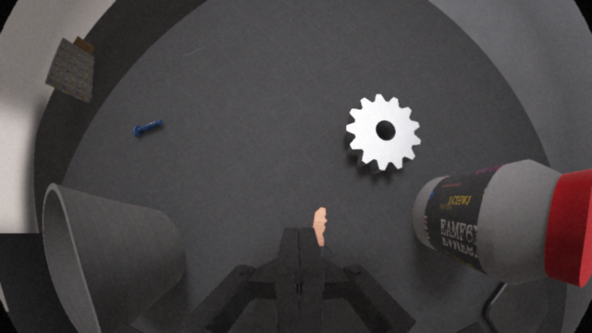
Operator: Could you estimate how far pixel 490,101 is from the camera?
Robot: 9.7 centimetres
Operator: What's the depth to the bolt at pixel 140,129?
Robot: 12.5 centimetres
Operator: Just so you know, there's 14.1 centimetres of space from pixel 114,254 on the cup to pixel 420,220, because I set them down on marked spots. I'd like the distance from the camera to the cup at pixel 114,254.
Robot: 5.3 centimetres
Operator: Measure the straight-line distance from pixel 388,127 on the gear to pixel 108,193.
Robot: 22.9 centimetres
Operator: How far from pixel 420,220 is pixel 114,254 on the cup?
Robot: 14.1 centimetres
